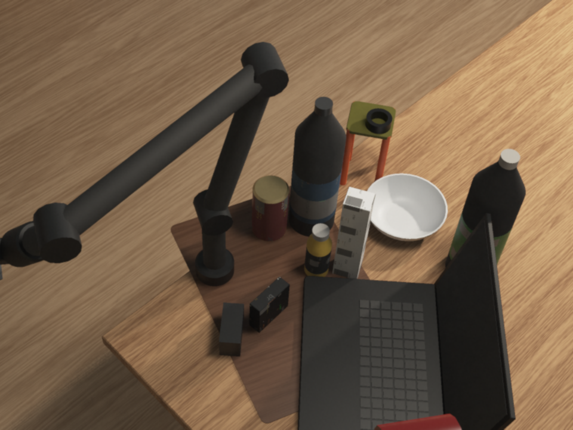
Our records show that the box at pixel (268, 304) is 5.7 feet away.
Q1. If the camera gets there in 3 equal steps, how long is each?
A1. 1.9 feet

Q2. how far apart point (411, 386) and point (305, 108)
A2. 5.5 feet

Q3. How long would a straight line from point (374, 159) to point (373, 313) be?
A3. 1.4 feet

